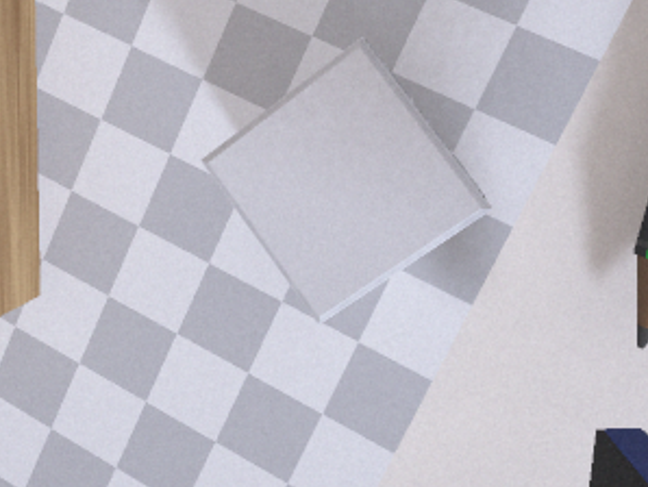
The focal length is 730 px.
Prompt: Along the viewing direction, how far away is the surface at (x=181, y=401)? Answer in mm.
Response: 148 mm.

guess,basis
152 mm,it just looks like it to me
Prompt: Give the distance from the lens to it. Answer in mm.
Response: 148 mm.

